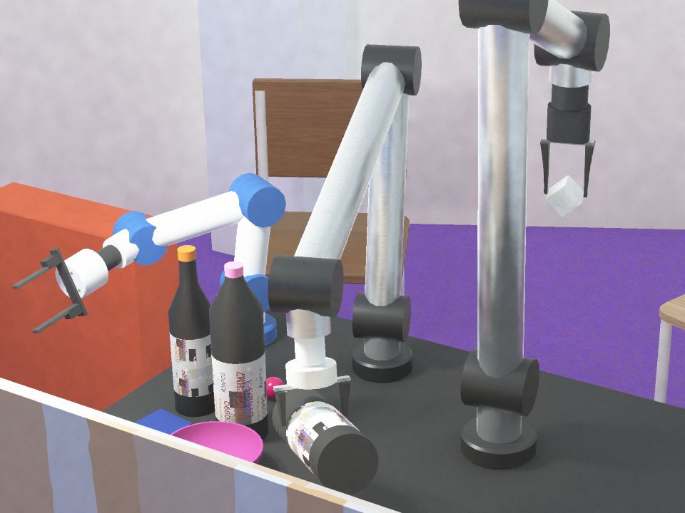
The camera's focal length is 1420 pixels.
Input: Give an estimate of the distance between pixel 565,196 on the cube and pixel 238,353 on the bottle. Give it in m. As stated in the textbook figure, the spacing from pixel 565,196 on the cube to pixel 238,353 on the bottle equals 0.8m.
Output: 0.8m
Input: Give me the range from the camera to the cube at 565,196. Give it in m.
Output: 3.1m
